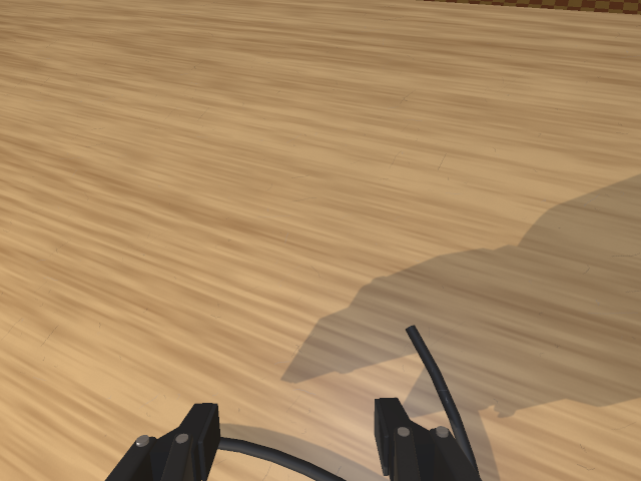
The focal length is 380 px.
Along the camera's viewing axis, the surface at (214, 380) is 20.6 cm out.
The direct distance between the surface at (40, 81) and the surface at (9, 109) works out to 4 cm.
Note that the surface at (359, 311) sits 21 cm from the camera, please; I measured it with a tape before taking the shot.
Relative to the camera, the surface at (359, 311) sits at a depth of 21 cm.
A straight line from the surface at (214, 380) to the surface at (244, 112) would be 20.3 cm long.
